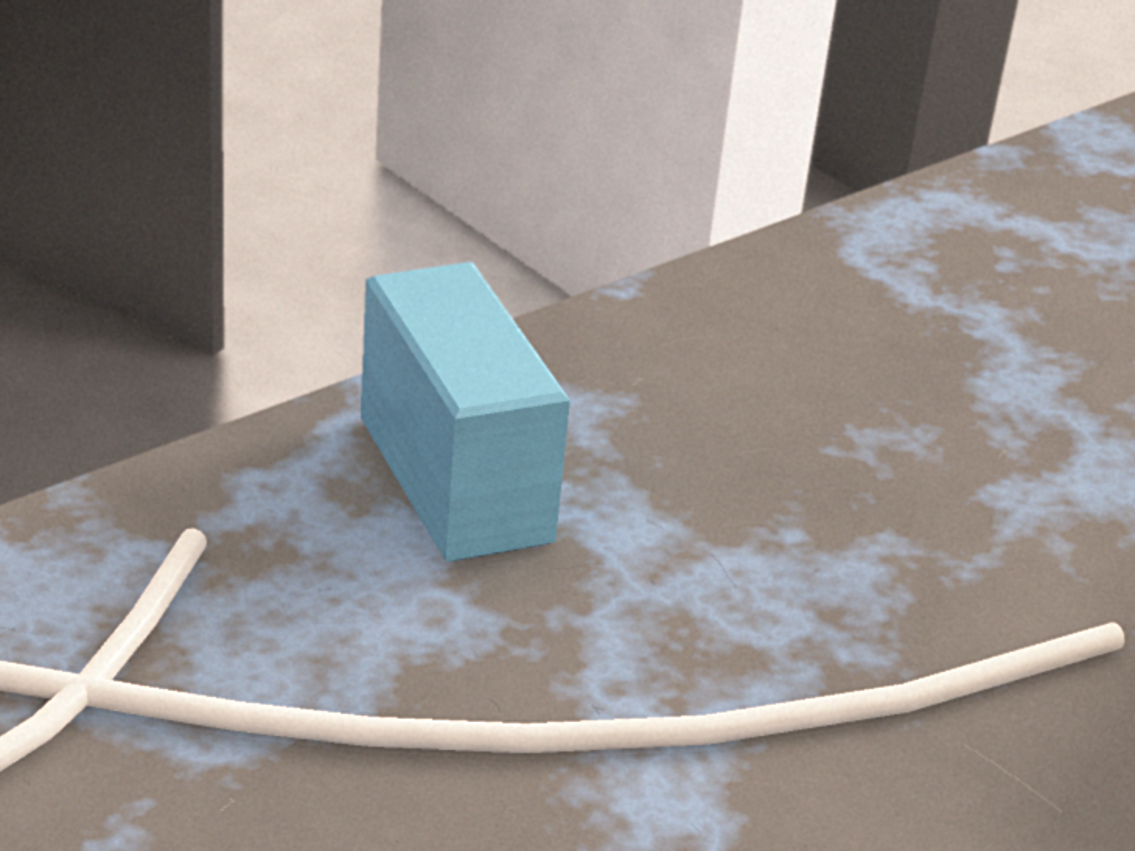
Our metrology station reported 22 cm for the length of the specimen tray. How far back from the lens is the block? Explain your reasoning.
Real span ≈ 5.8 cm
Edges: (385, 274), (545, 543)
Span in the image = √((545 − 385)² + (543 − 274)²) = 313 px
Focal length ≈ 2480 px
Distance = focal length × real span ÷ span in the image = 2480 × 5.8 ÷ 313 = 46.0 cm
